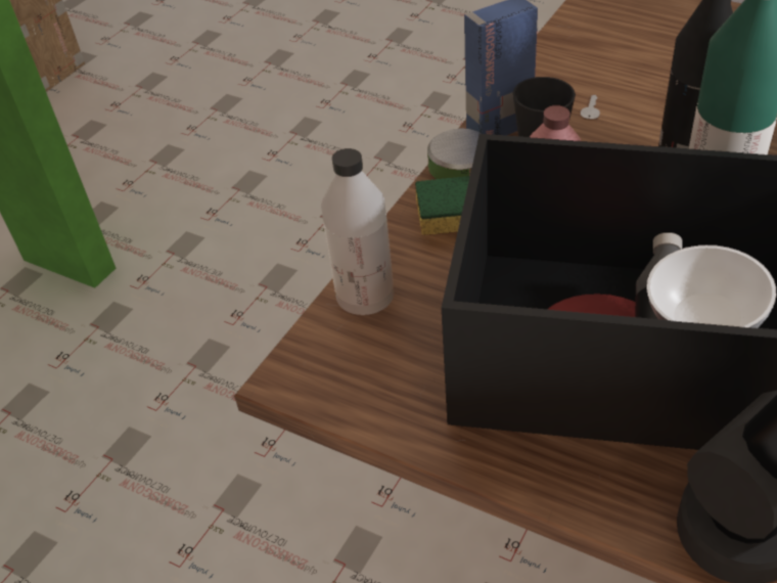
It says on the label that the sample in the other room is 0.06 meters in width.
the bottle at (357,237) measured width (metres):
0.064
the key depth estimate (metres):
1.321
